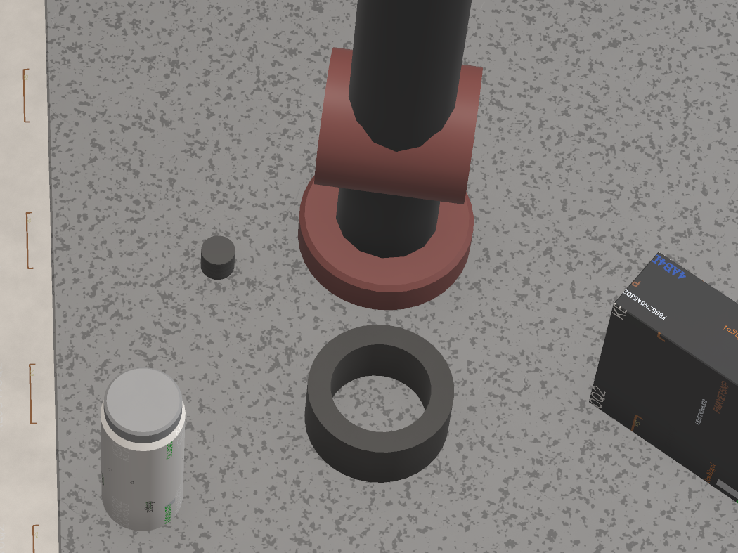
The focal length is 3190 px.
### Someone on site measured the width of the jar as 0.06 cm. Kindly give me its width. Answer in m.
0.06 cm can't be right. It looks like about 0.06 m.

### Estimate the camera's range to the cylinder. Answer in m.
The cylinder sits about 2.49 m away.

